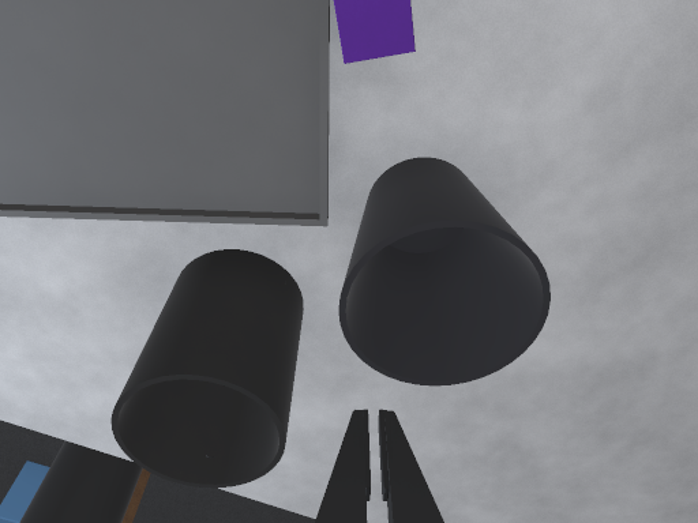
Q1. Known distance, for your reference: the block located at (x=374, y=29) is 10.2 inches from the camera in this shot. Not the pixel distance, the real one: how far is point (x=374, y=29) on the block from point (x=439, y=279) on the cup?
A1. 6.3 inches.

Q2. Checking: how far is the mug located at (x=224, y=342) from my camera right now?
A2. 11.6 inches.

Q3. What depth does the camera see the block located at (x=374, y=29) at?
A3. 10.2 inches.

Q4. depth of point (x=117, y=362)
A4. 17.2 inches.

